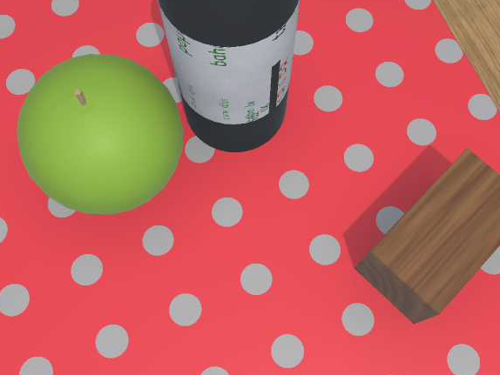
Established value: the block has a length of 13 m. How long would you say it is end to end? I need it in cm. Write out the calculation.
13 m can't be right, so I'll go by the picture.
Depth ≈ 30.9 cm
Opposite edges: (388, 300), (499, 175)
Size in pixels = √((499 − 388)² + (300 − 175)²) = 167 px
Focal length ≈ 610 px
Physical size = depth × size in pixels / focal length = 30.9 × 167 / 610 = 8.5 cm
